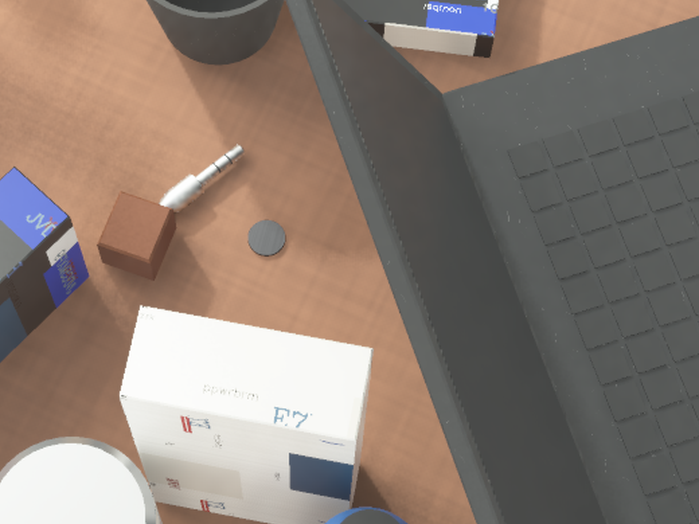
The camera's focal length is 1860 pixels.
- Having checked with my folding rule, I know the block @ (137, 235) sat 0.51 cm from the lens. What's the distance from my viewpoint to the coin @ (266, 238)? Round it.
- Close to 94 cm.
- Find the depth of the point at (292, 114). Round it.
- The point at (292, 114) sits about 96 cm away.
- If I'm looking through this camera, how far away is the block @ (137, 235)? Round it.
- That 0.51 cm doesn't fit this picture. I'd estimate 91 cm.
